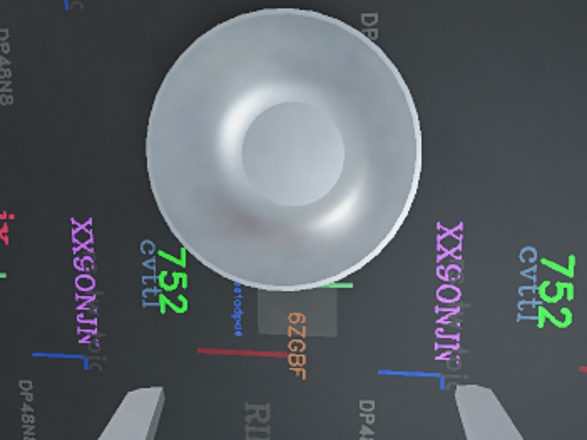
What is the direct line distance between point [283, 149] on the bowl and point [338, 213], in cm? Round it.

6

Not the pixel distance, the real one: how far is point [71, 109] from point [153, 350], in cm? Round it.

19

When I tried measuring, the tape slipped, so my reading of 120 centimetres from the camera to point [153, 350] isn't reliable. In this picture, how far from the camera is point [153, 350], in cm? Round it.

39

